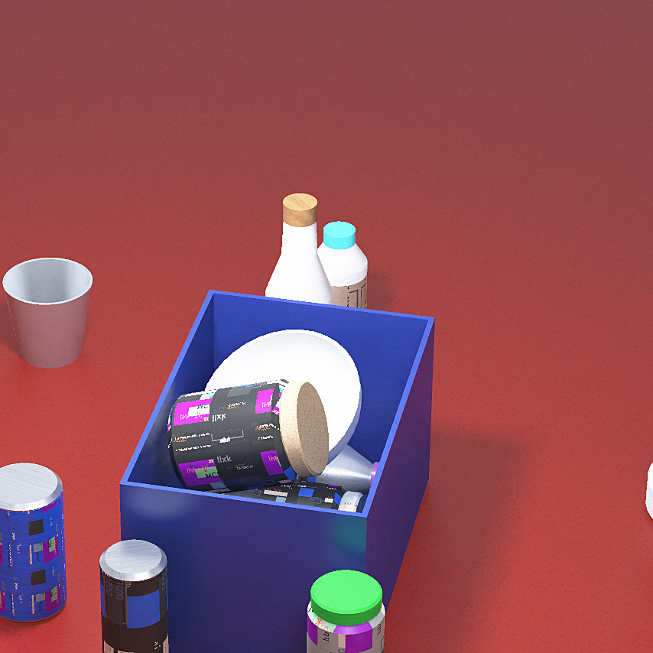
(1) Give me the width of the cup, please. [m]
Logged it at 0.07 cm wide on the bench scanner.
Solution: It looks closer to 0.07 meters, so I'd double-check that 0.07 cm.
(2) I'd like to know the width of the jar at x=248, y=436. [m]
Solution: ~0.08 meters
